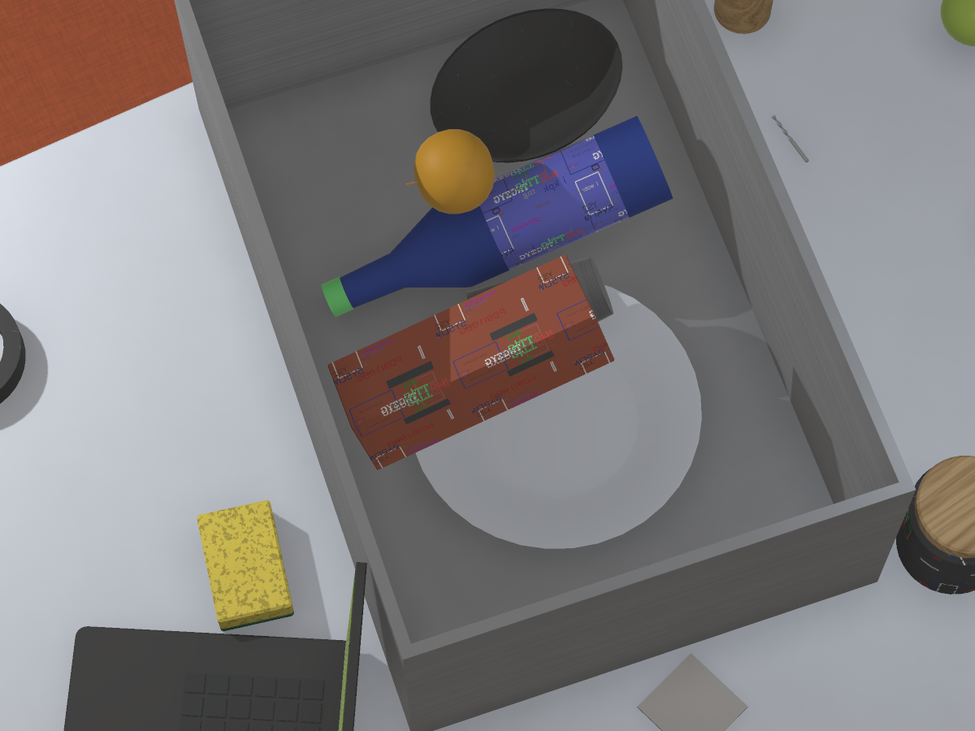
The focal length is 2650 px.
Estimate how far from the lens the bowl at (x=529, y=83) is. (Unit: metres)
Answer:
The bowl at (x=529, y=83) sits 2.31 m from the camera.
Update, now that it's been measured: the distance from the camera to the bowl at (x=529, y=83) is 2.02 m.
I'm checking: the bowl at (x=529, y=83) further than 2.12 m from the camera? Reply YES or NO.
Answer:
NO
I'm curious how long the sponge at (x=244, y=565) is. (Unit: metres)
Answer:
The true length of the sponge at (x=244, y=565), not its pixel size, is 0.09 m.
